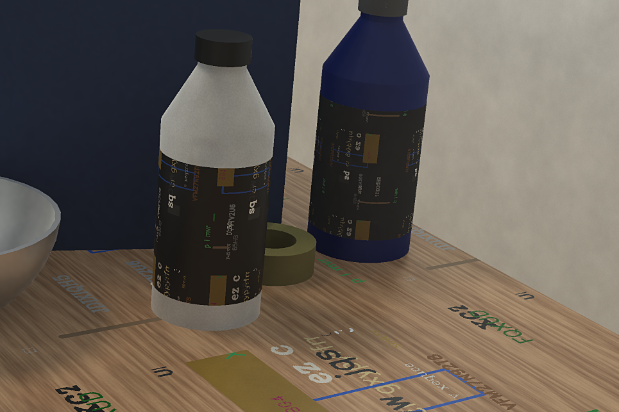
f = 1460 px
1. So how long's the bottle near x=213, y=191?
about 162 mm
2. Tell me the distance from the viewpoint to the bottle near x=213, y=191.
about 764 mm
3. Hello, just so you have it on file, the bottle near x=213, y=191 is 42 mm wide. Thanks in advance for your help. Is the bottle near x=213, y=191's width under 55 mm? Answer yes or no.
yes
